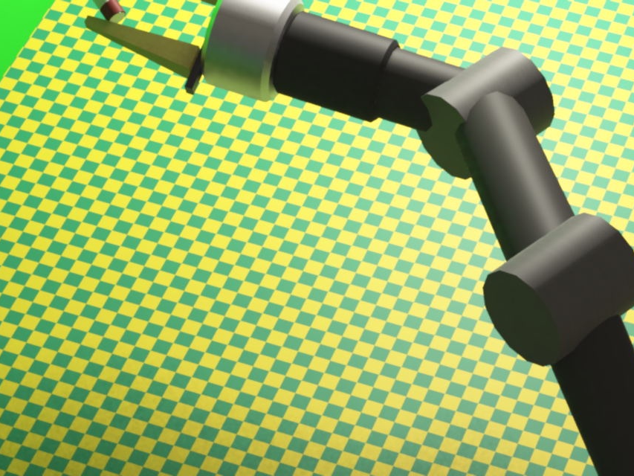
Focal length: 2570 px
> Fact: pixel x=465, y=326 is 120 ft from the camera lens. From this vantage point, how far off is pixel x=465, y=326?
I think there's been a mix-up: it looks like 6.1 ft, not 120 ft.
